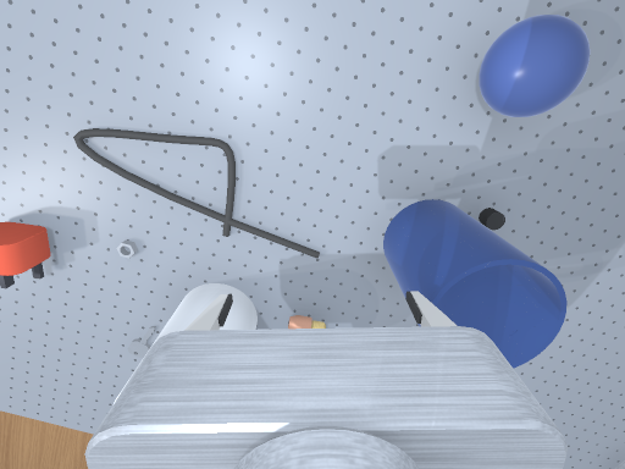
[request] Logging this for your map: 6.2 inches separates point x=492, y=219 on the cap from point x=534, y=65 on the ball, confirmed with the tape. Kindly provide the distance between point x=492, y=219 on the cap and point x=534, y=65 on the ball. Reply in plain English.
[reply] Straight-line distance, point x=492, y=219 on the cap to point x=534, y=65 on the ball: 6.2 inches.
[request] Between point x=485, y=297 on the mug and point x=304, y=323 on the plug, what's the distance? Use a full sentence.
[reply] The Euclidean distance from point x=485, y=297 on the mug to point x=304, y=323 on the plug measures 8.2 inches.
